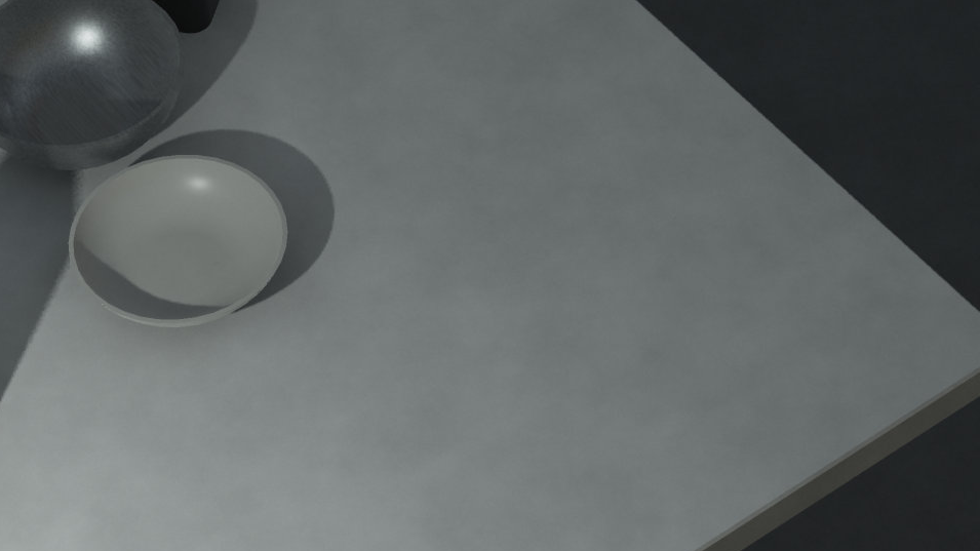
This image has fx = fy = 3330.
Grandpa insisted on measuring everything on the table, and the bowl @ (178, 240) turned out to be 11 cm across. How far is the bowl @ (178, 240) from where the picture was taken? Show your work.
True span = 11.0 cm, as given
Edges: (69, 241), (285, 241)
Apparent span = 285 − 69 = 216 px
Distance = focal length × true span ÷ apparent span = 3330 × 11.0 ÷ 216 = 169.6 cm
